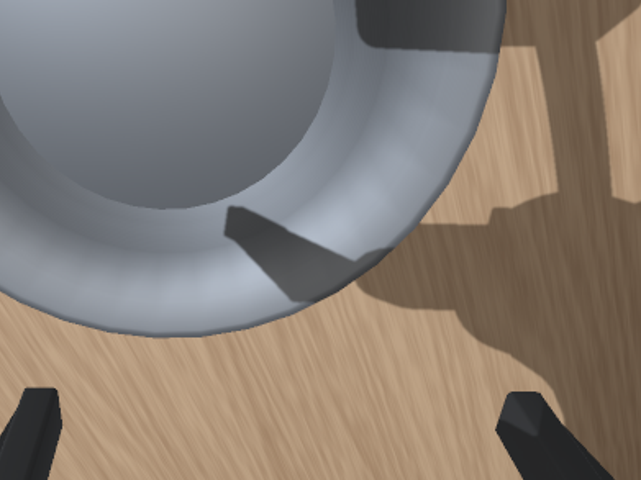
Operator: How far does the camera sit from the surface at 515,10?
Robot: The camera sees the surface at 515,10 at a depth of 19.5cm.
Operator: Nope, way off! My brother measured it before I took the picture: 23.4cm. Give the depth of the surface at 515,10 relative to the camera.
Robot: The distance between the lens and the surface at 515,10 is 23.4cm.
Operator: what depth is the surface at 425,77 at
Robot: Seen from the camera, the surface at 425,77 lies at a depth of 22cm.
